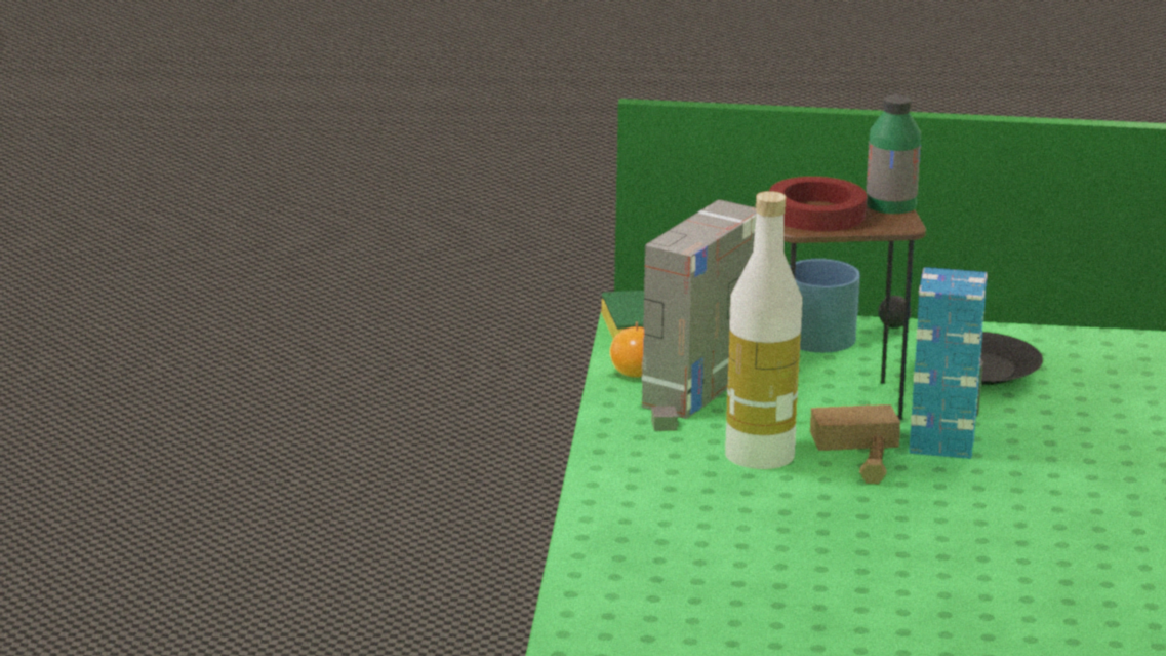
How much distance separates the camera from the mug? 3.58 meters
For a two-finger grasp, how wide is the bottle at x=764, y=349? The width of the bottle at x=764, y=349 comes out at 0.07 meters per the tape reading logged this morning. 0.07 meters
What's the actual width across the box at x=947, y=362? 0.06 meters
